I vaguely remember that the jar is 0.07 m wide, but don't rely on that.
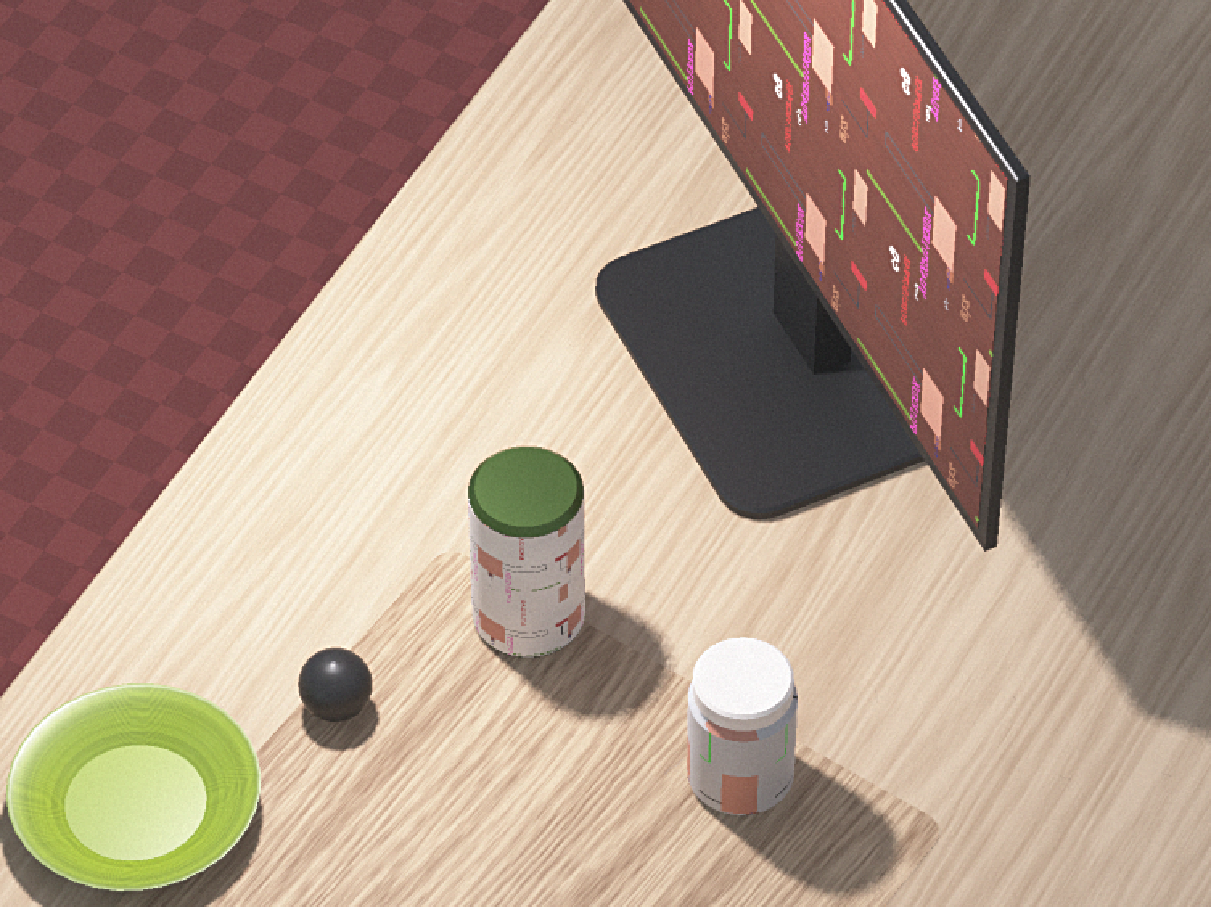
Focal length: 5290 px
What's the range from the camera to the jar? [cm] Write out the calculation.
Actual size ≈ 5.9 cm
Edges: (689, 724), (795, 728)
Apparent size = sqrt((795 - 689)^2 + (728 - 724)^2) = 106 px
Depth = focal length * actual size / apparent size = 5290 * 5.9 / 106 = 294.4 cm
